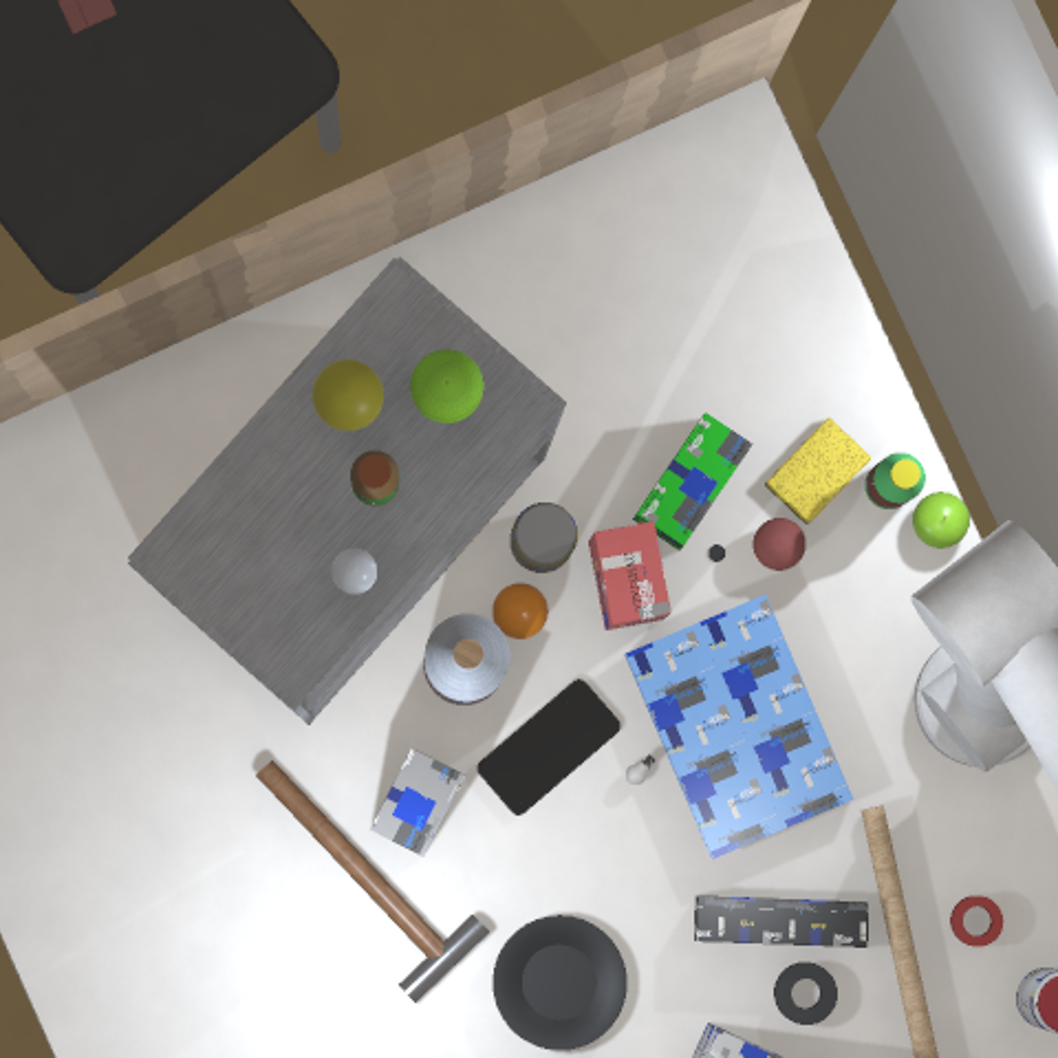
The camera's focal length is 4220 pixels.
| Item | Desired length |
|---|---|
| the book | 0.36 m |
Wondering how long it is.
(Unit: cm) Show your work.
Depth: about 451.0 cm
Endpoints: (694, 623), (782, 828)
Apparent size = sqrt((782 - 694)^2 + (828 - 623)^2) = 223 px
True size = depth * apparent size / focal length = 451.0 * 223 / 4220 = 23.8 cm
